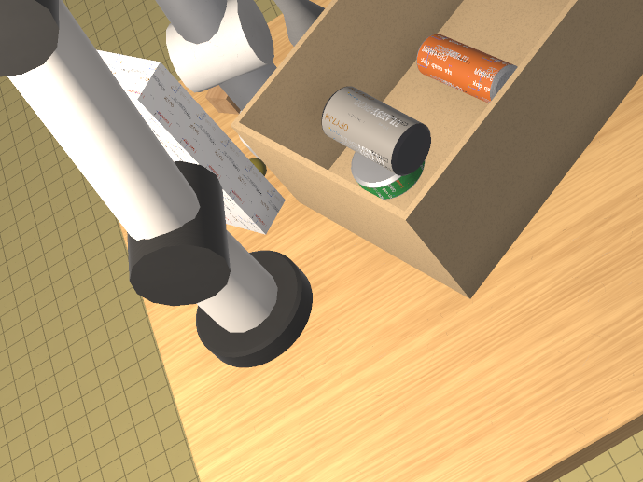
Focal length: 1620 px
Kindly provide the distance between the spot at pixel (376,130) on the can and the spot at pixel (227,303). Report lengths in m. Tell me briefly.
Estimated: 0.26 m.

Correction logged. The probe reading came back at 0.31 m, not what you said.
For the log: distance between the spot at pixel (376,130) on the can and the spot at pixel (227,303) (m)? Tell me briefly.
It's 0.31 m.

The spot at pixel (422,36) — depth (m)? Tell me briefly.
The camera is 2.4 m from the spot at pixel (422,36).

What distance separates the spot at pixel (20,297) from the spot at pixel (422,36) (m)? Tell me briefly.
Straight line: 1.96 m.

